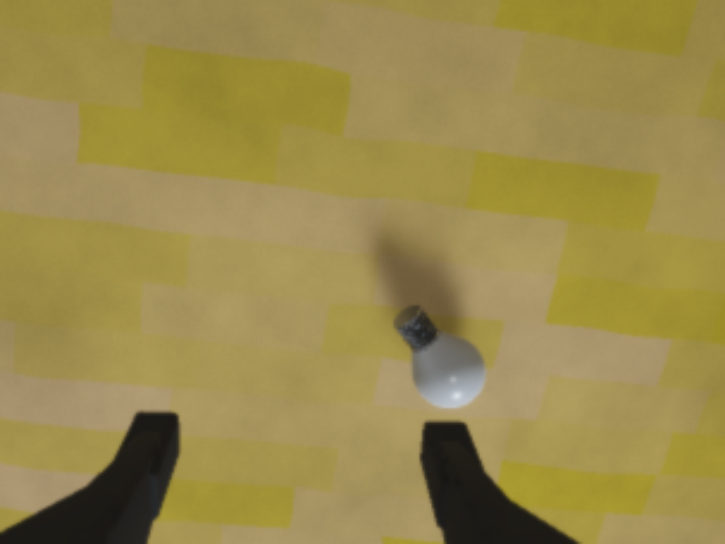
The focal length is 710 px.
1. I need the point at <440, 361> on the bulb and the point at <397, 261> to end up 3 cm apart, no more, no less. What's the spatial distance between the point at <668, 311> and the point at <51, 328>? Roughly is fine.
23 cm
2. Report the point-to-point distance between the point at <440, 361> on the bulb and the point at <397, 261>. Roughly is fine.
4 cm
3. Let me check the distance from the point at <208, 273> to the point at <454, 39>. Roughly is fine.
11 cm
